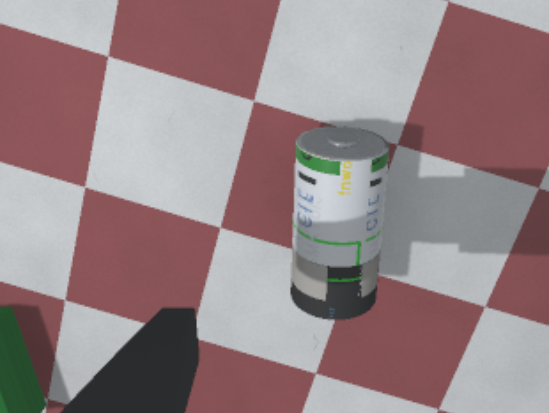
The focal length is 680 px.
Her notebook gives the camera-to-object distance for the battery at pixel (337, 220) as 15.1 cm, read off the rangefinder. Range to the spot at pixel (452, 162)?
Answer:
About 16.3 cm
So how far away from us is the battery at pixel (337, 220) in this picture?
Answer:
15.1 cm
